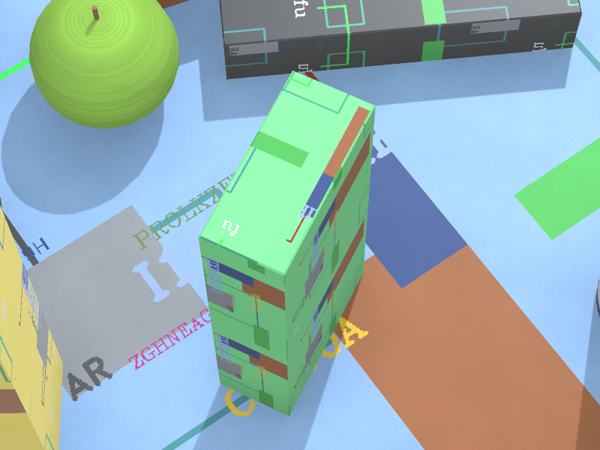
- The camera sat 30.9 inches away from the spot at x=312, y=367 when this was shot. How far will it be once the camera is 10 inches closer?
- It works out to 20.9 inches.
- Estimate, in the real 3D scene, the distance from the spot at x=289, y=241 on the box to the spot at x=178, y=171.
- Going straight from the spot at x=289, y=241 on the box to the spot at x=178, y=171 covers 8.3 inches.
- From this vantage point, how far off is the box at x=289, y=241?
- The camera depth at the box at x=289, y=241 is 24.9 inches.
